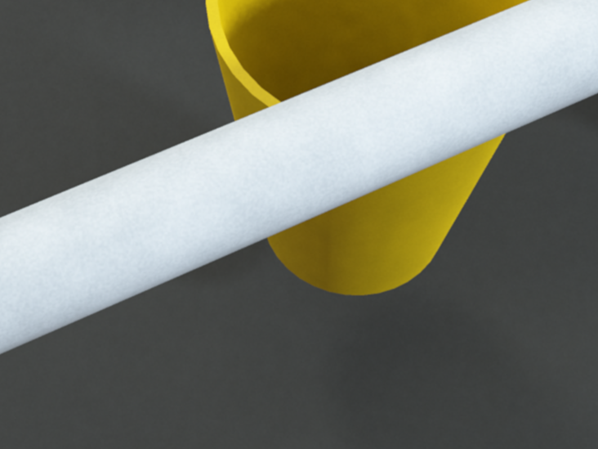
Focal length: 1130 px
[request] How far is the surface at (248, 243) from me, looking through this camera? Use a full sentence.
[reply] The range from the camera to the surface at (248, 243) is 24 cm.
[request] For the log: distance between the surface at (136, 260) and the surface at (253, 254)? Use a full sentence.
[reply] Measured point to point, the surface at (136, 260) and the surface at (253, 254) are 20.7 cm apart.
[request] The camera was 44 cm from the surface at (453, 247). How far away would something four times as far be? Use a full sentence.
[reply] Going by the figure you gave, it's 176 cm.
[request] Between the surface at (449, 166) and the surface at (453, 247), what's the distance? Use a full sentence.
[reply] The vector from the surface at (449, 166) to the surface at (453, 247) has a length of 15.1 cm.
